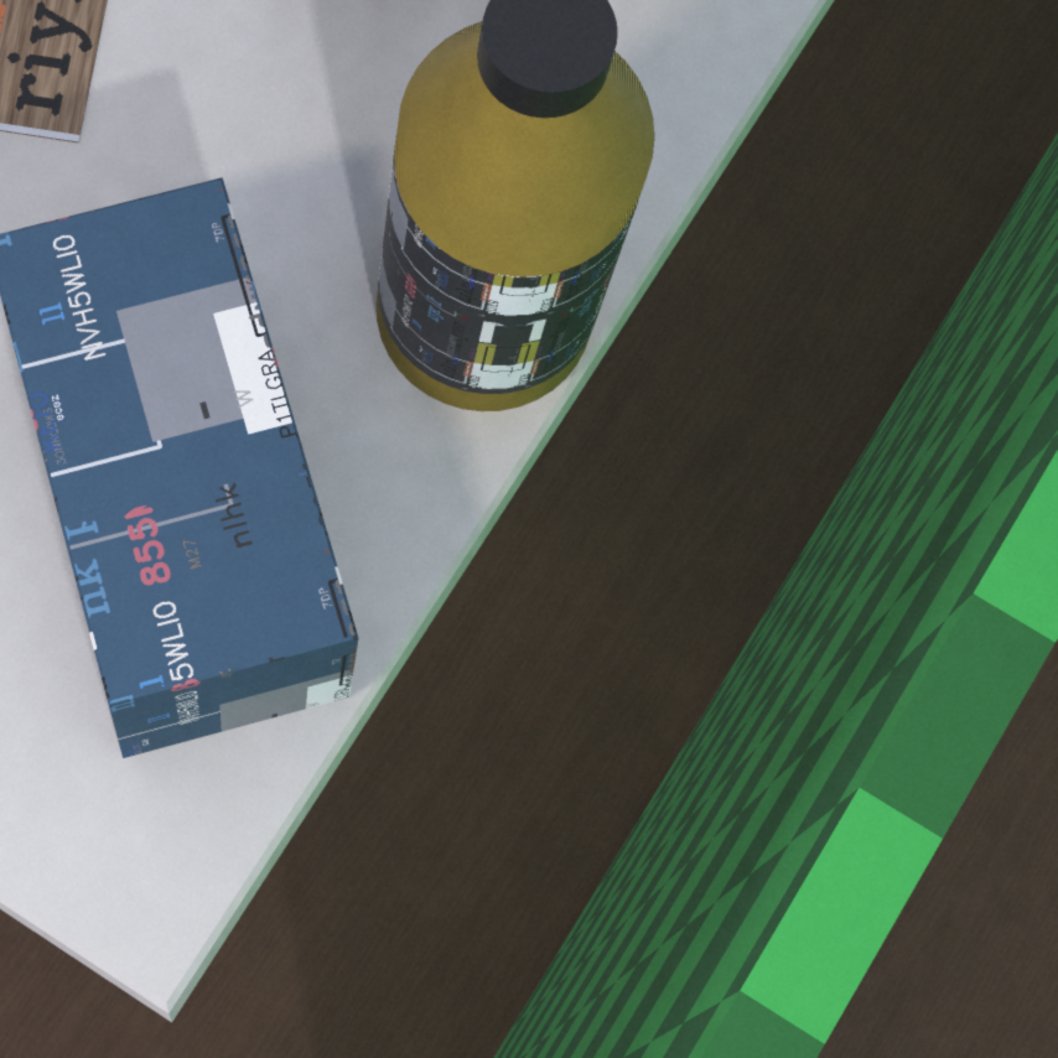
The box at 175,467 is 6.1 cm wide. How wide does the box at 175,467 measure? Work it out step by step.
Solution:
Real span = 6.1 cm (as stated)
No estimate is needed, so the answer is 6.1 cm.
